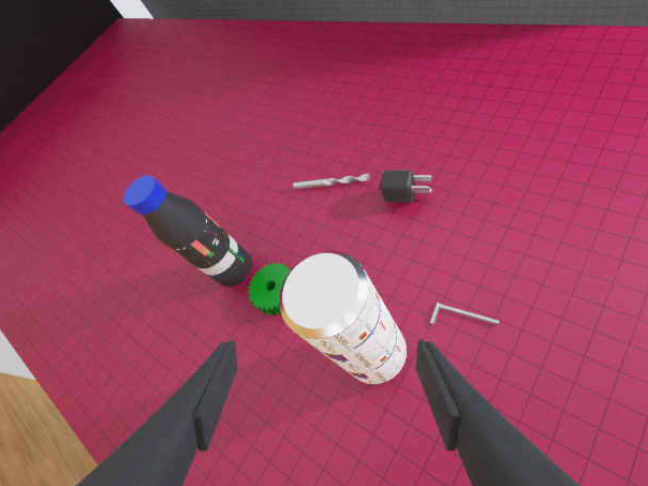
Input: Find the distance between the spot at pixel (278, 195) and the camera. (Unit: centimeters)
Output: Around 44.7 cm.
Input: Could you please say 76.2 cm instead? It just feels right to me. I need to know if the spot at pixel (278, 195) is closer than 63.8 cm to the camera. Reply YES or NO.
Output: YES.
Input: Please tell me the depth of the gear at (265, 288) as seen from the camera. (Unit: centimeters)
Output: Around 36.6 cm.
